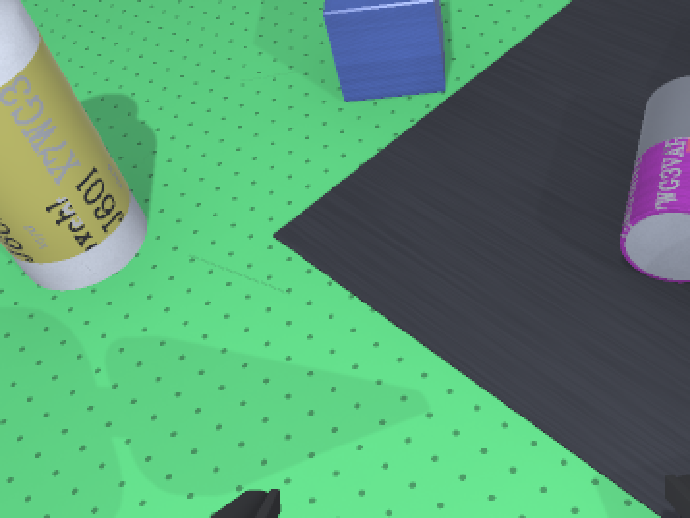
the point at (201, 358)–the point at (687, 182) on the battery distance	159 mm
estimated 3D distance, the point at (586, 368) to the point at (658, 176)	61 mm
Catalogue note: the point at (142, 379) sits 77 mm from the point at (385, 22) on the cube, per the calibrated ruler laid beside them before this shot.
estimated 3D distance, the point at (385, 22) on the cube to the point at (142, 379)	77 mm
